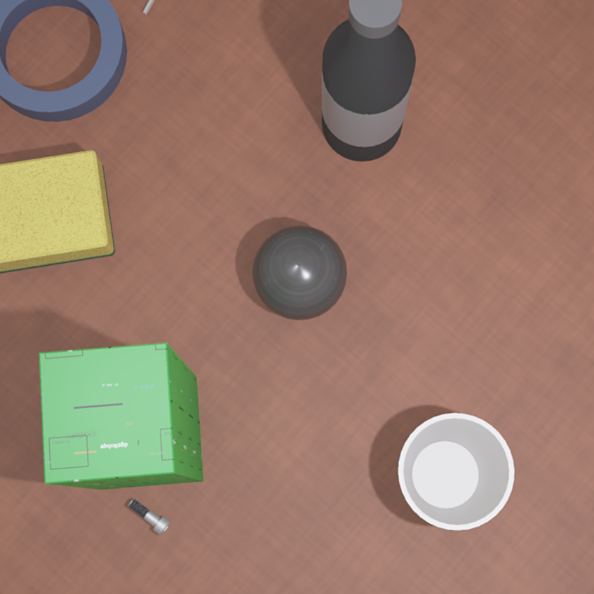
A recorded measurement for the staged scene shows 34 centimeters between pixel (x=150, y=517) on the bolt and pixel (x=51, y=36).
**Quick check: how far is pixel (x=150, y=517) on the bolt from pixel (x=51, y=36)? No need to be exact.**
34 centimeters.

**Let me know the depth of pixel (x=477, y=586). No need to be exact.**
About 84 centimeters.

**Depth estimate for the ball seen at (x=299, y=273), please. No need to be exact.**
About 82 centimeters.

